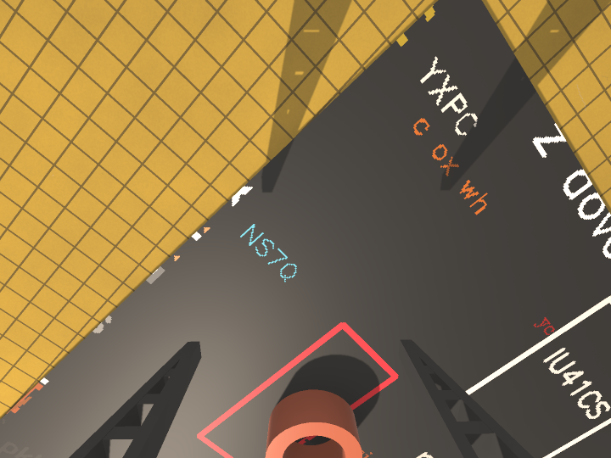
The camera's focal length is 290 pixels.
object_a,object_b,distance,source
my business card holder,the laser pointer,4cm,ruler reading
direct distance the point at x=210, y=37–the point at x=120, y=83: 4cm
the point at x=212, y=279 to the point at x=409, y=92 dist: 12cm
